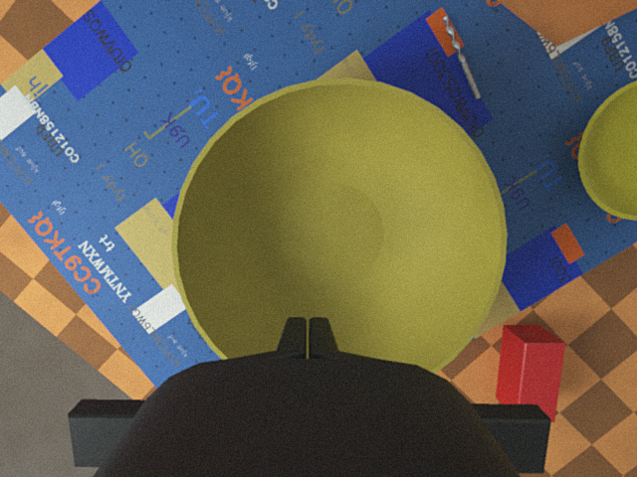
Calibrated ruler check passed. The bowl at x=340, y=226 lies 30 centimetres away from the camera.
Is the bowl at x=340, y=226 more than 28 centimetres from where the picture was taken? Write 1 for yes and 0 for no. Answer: 1
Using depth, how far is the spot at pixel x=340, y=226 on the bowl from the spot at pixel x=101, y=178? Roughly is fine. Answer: 19 centimetres
